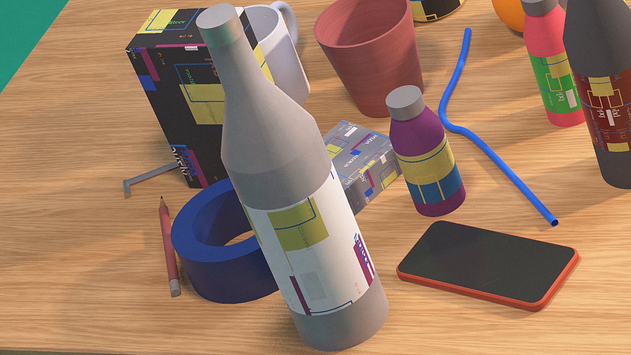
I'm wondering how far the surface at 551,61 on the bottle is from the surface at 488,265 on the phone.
0.2 m
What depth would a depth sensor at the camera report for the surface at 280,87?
1.7 m
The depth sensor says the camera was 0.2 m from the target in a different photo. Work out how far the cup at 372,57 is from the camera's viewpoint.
1.6 m
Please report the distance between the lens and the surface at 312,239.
1.4 m
